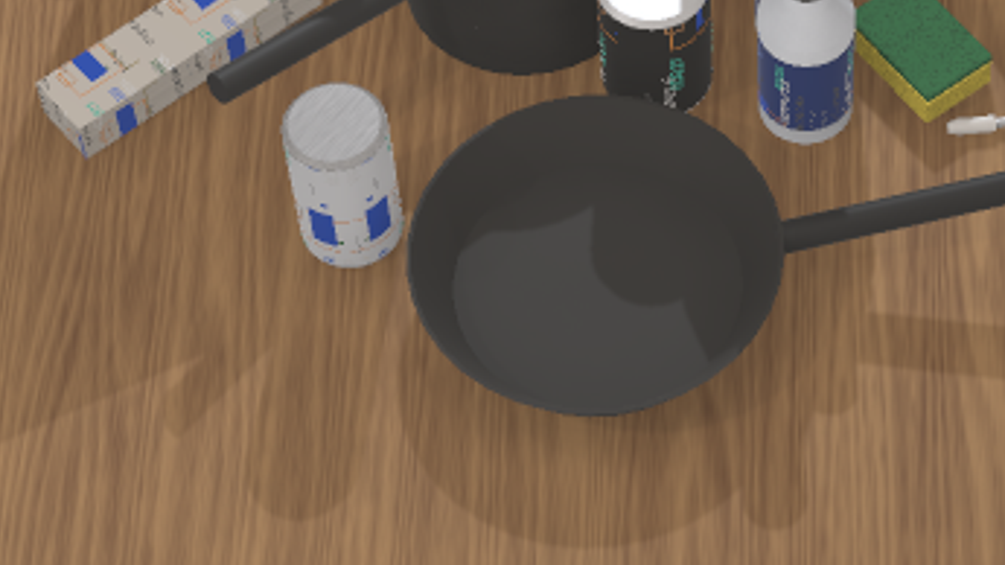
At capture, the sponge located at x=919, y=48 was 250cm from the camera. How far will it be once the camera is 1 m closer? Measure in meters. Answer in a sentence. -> That comes to 1.5 m.
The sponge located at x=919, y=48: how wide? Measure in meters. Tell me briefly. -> 0.06 m
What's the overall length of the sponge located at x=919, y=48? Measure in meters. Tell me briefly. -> 0.09 m end to end.
